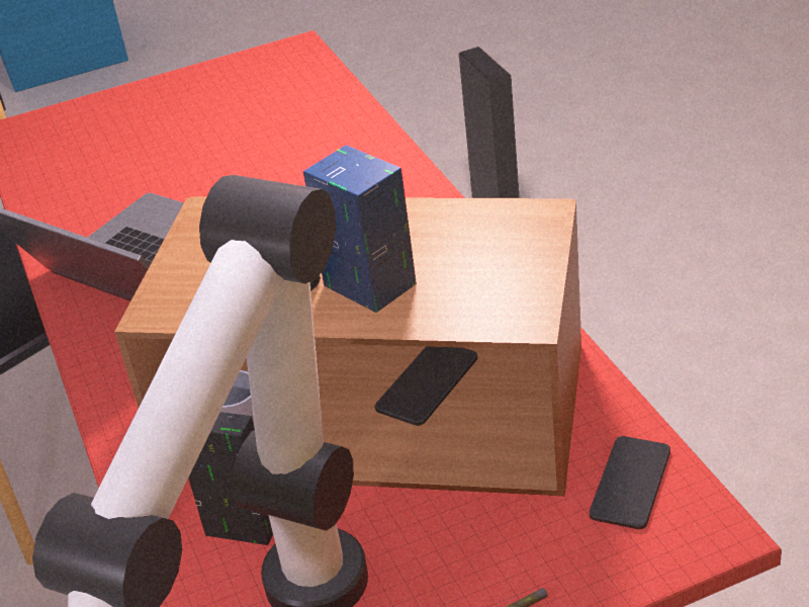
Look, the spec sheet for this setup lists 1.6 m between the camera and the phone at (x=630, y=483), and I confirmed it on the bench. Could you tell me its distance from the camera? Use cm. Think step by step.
Distance from the camera ≈ 160.0 cm (given)
Answer: 160.0 cm
